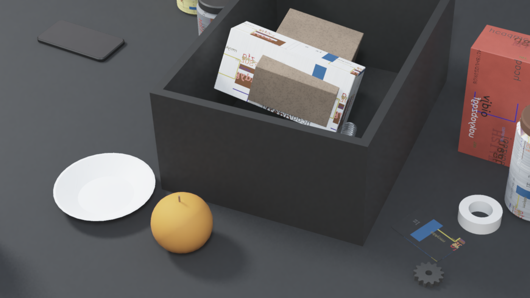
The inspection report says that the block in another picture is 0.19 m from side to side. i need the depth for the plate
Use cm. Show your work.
Actual size ≈ 14.0 cm
Edges: (53, 194), (154, 179)
Size in the image = √((154 - 53)² + (194 - 179)²) = 102 px
Focal length ≈ 1000 px
Distance = focal length × actual size / size in the image = 1000 × 14.0 / 102 = 137.3 cm
